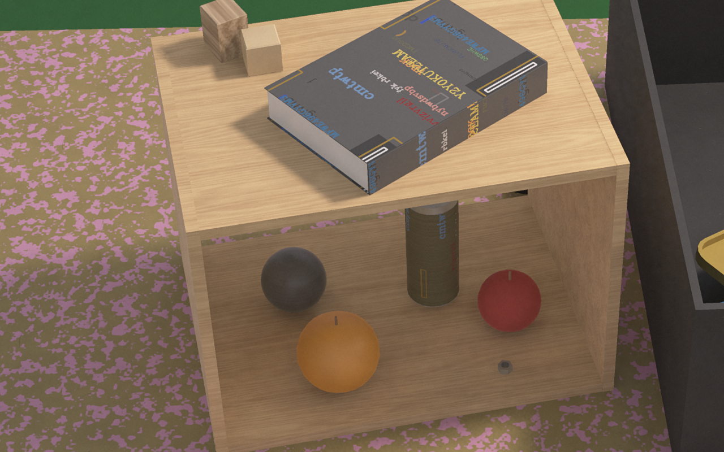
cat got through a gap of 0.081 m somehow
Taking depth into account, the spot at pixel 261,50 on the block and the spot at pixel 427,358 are 0.4 m apart.
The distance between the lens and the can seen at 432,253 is 1.8 m.
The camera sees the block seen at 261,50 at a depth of 1.7 m.
